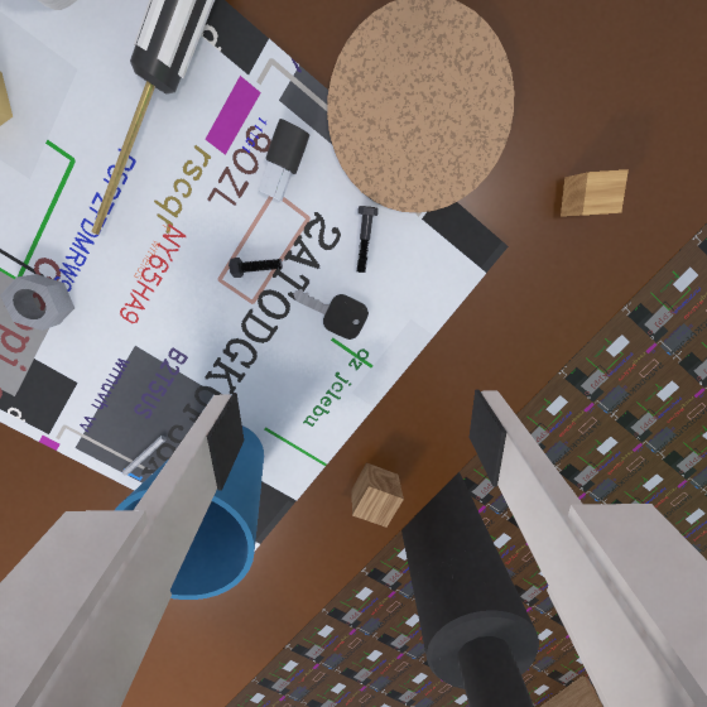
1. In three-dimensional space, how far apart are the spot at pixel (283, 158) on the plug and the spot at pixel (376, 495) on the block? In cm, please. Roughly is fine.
20cm
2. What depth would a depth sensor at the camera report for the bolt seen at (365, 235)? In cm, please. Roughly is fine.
20cm
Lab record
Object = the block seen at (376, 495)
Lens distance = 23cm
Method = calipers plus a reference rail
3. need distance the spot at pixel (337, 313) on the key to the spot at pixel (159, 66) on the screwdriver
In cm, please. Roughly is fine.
14cm
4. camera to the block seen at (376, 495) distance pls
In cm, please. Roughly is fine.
23cm
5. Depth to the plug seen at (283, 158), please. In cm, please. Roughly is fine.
18cm
